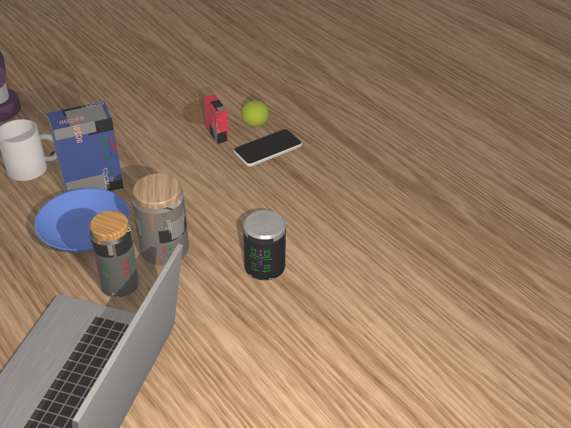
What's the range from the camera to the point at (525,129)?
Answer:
172.2 cm.
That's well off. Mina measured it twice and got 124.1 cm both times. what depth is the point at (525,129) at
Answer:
124.1 cm.
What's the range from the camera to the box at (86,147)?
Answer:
104.8 cm.
